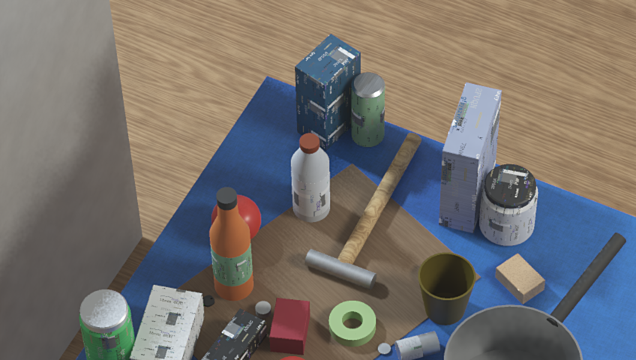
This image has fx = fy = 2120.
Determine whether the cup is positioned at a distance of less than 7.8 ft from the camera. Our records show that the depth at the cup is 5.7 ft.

Yep

